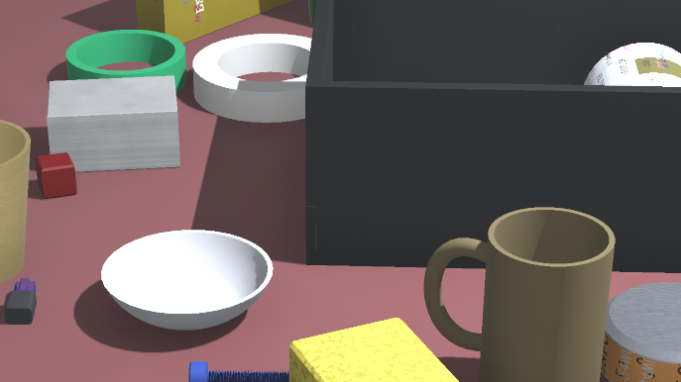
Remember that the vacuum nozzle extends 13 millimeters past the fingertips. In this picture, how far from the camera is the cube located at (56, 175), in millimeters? 1127 millimeters
